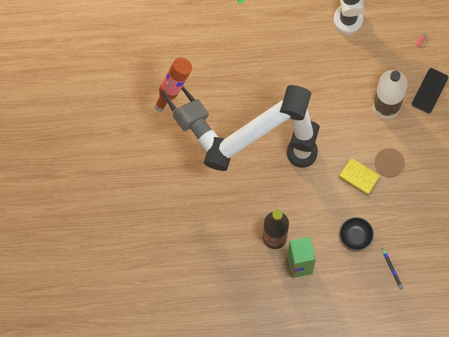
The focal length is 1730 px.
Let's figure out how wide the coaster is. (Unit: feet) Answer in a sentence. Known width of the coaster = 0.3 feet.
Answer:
The coaster has a width of 0.3 feet.
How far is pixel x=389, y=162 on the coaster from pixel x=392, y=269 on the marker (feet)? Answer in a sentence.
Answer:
From pixel x=389, y=162 on the coaster to pixel x=392, y=269 on the marker it is 1.1 feet.
